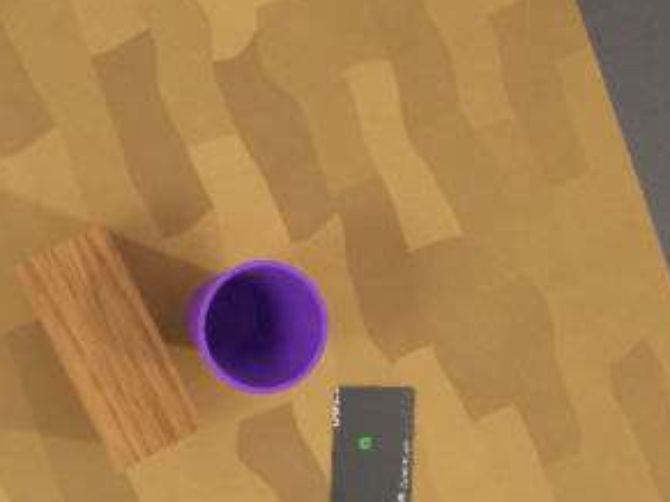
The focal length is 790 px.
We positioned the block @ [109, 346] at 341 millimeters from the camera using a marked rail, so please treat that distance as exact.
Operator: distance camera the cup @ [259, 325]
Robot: around 414 millimeters
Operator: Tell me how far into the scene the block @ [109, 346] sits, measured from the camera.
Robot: 341 millimeters
